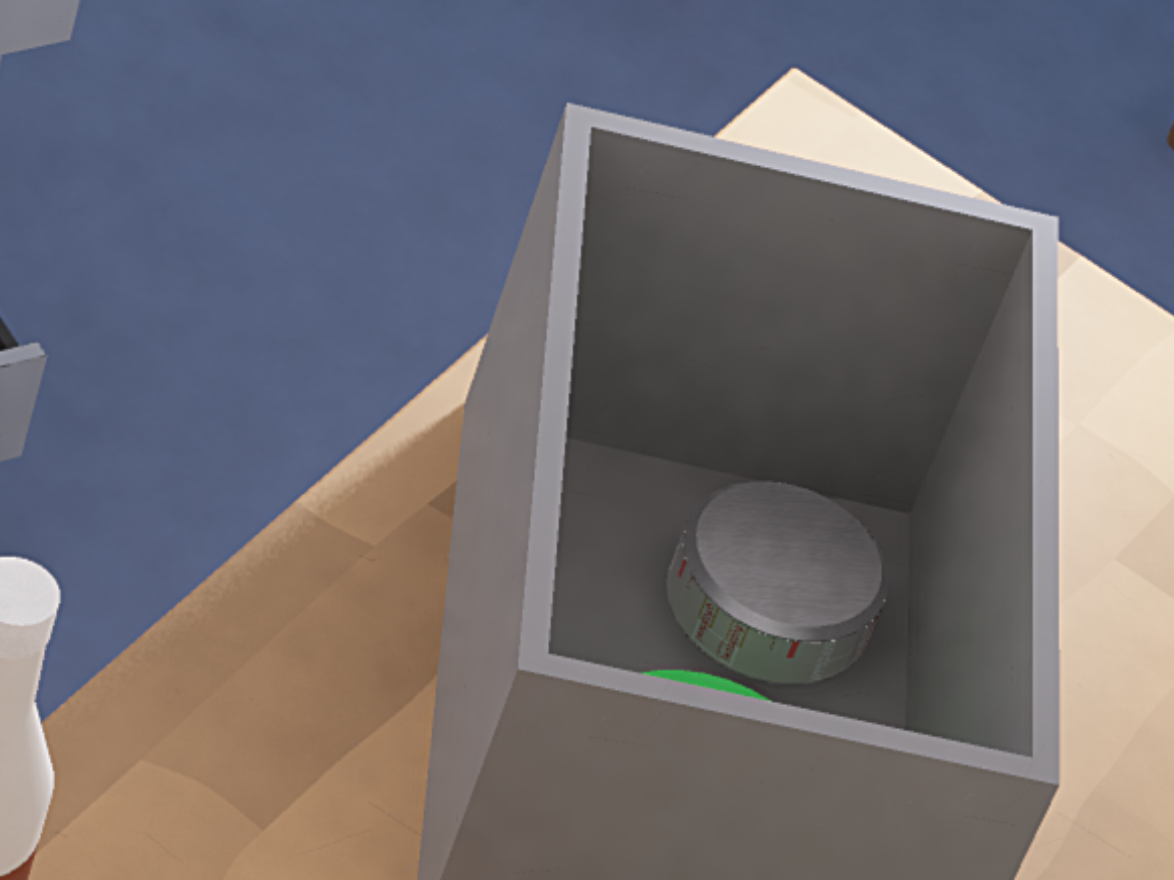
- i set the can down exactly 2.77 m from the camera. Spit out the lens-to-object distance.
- 2.77 m
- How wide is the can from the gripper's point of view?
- 0.1 m
